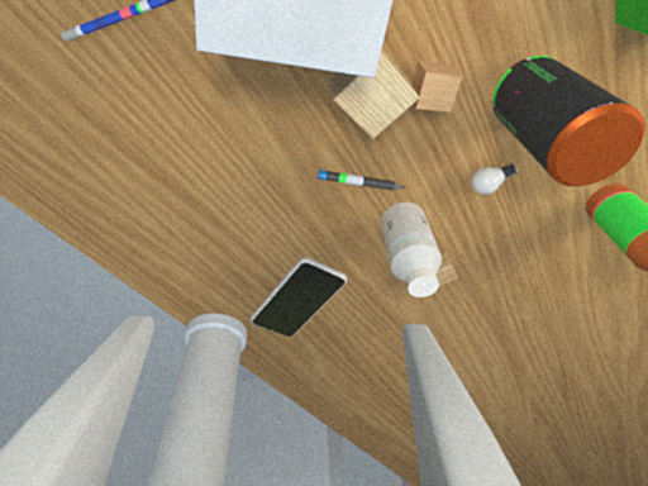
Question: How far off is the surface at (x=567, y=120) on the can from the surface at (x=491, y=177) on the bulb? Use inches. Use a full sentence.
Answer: A straight line from the surface at (x=491, y=177) on the bulb to the surface at (x=567, y=120) on the can would be 5.3 in long.

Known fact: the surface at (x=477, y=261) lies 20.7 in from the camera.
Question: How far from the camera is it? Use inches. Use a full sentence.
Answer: The distance between the lens and the surface at (x=477, y=261) is 20.7 in.

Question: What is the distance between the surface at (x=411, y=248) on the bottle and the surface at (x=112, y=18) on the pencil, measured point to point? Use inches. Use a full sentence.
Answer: Going straight from the surface at (x=411, y=248) on the bottle to the surface at (x=112, y=18) on the pencil covers 13.1 in.

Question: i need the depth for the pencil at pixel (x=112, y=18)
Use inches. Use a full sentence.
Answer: The z-distance from the camera to the pencil at pixel (x=112, y=18) is 12.5 in.

